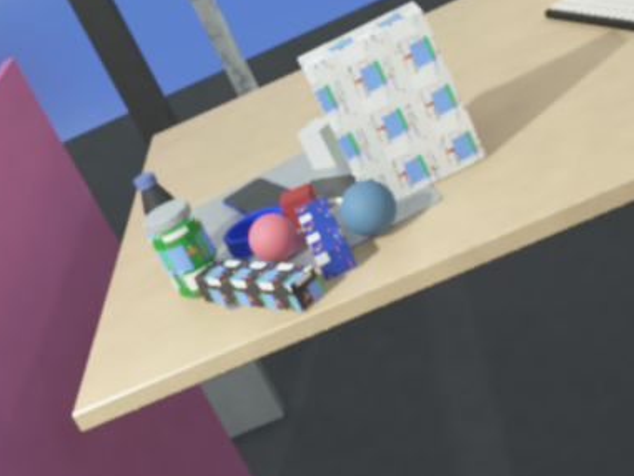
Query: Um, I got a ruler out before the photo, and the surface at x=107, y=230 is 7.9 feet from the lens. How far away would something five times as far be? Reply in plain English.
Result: It works out to 39.5 feet.
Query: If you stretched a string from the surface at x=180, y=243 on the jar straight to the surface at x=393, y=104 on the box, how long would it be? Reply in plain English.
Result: It comes to 0.9 feet.
